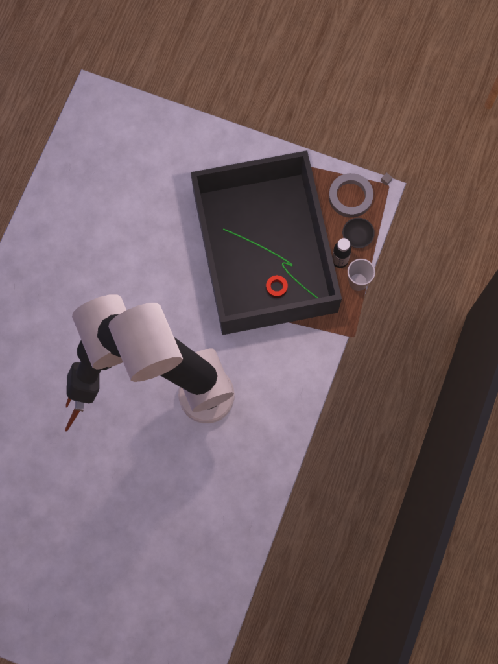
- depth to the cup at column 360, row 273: 2.78m.
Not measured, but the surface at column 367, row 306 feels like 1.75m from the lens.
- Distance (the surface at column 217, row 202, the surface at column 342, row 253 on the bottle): 0.37m.
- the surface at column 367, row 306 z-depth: 3.66m.
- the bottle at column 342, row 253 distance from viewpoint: 2.7m.
